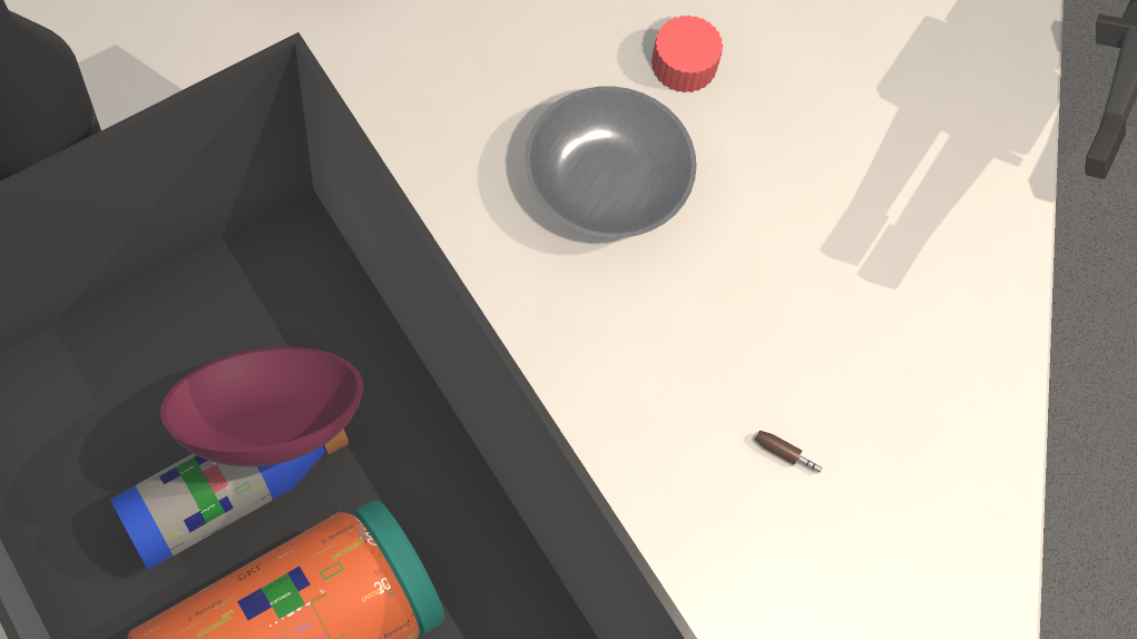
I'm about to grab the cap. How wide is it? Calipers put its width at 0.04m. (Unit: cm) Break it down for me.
Physical size ≈ 4.0 cm (your figure)
Answer: 4.0 cm
